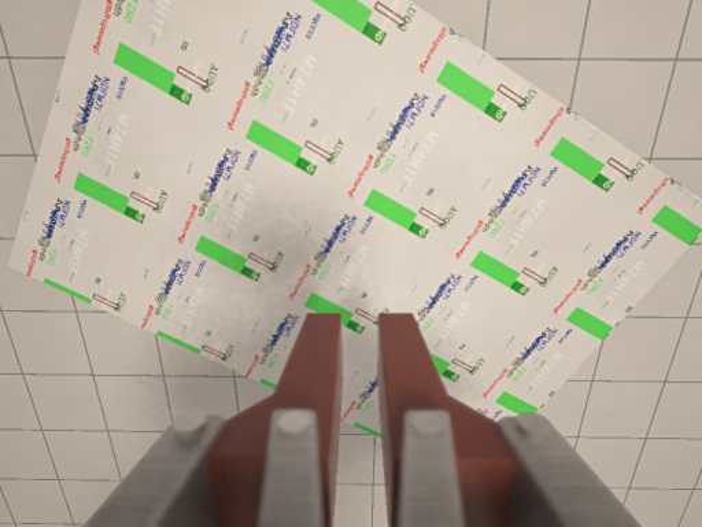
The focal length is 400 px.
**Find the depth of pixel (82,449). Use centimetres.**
around 21.8 centimetres

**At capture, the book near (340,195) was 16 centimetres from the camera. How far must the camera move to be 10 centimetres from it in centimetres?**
6 centimetres

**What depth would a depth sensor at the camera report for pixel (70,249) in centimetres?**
around 17 centimetres

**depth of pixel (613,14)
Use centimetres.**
around 14.5 centimetres

